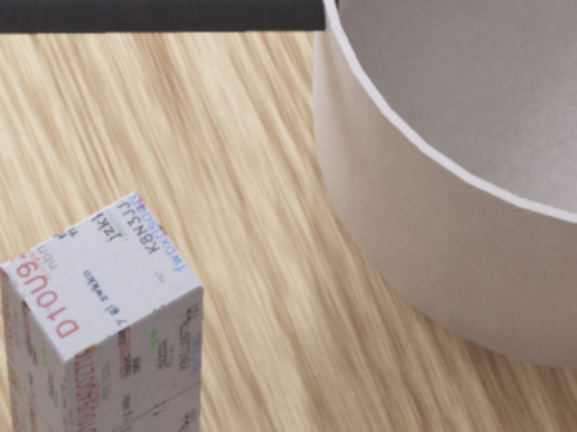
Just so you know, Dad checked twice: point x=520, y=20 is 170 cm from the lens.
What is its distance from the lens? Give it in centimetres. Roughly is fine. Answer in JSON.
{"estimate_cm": 170}
